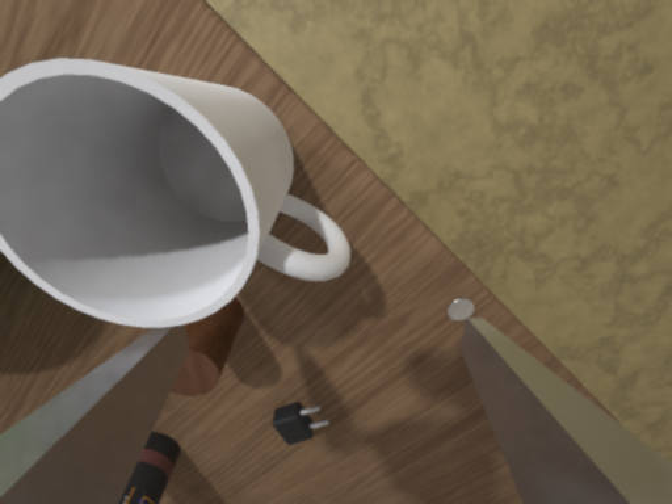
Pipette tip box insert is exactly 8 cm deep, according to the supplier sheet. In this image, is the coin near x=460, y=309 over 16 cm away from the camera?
Yes
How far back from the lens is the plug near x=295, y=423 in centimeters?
24 cm
